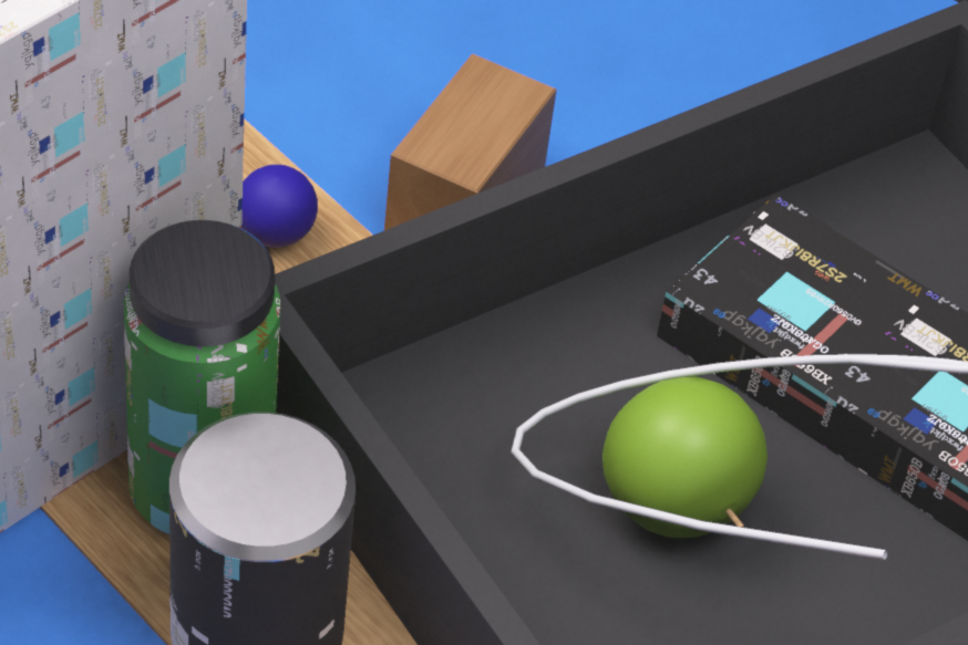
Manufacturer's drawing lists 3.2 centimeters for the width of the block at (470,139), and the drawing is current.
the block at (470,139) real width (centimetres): 3.2
